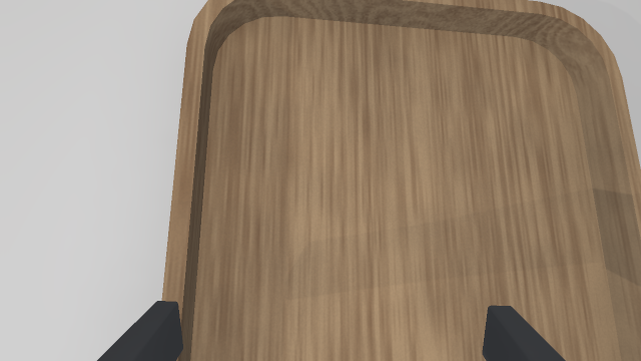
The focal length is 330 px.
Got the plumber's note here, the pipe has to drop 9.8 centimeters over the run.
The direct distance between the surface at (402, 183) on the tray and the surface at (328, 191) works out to 3.1 centimeters.
